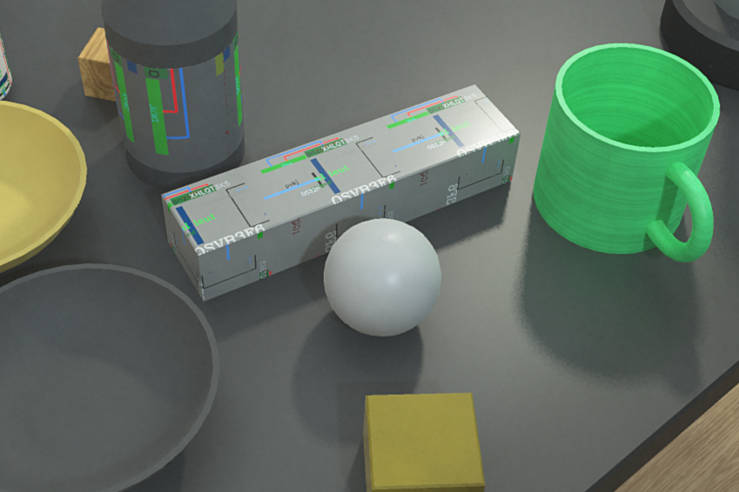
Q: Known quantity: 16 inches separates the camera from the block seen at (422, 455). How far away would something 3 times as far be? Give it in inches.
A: 48 inches
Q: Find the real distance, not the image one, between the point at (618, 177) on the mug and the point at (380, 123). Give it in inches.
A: around 4.4 inches
